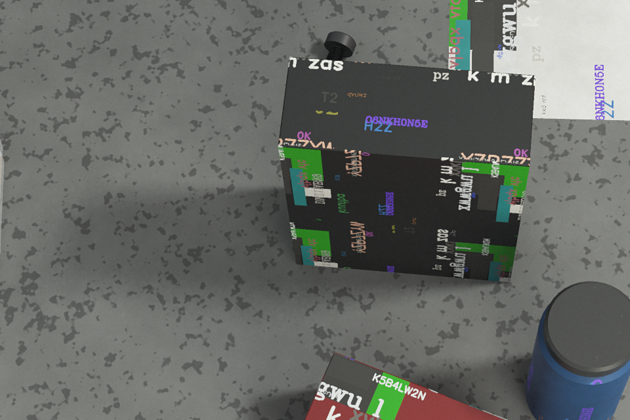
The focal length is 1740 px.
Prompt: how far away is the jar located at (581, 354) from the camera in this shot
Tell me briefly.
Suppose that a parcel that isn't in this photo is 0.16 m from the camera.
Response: 1.061 m or so.

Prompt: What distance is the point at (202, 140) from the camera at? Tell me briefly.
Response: Its depth is about 1.293 m.

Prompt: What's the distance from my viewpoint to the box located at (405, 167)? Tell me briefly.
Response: The box located at (405, 167) sits about 1.072 m away.

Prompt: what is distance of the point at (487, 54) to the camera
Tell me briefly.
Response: Roughly 1.309 m.

